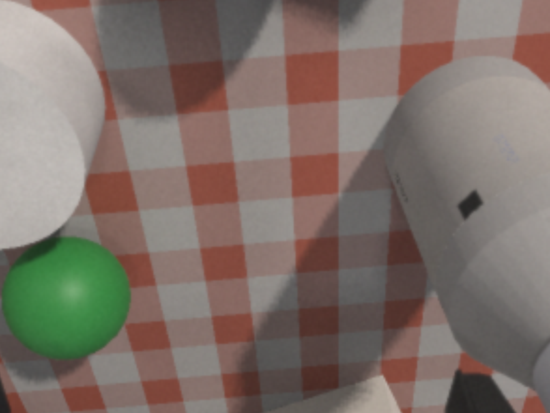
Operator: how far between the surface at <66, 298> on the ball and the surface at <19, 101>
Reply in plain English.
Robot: A straight line from the surface at <66, 298> on the ball to the surface at <19, 101> would be 2.5 inches long.
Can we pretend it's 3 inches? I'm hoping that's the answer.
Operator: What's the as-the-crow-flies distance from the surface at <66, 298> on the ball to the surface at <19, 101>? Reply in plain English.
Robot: A straight line from the surface at <66, 298> on the ball to the surface at <19, 101> would be 2.5 inches long.
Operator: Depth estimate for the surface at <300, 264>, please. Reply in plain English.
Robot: The depth of the surface at <300, 264> is 9 inches.
